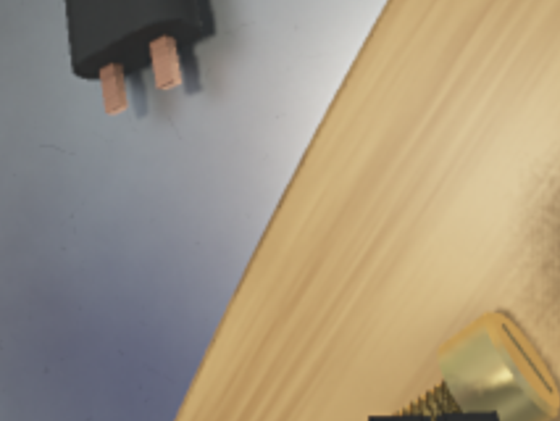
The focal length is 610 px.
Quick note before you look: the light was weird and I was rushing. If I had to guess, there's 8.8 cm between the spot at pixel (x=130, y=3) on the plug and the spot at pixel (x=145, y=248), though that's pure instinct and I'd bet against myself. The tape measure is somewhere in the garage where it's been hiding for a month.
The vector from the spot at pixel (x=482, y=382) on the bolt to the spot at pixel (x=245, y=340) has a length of 8.3 cm.
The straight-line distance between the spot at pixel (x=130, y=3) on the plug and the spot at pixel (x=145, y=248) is 7.9 cm.
